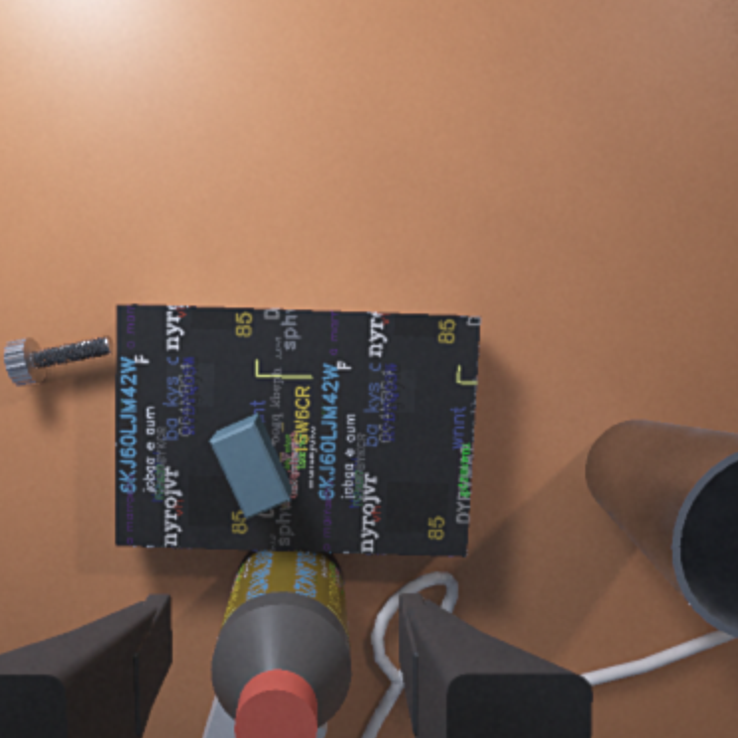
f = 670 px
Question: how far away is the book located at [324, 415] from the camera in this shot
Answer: 0.324 m.

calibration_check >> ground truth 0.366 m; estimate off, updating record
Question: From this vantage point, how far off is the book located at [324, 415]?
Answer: 0.366 m.

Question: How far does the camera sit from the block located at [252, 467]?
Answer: 0.337 m.

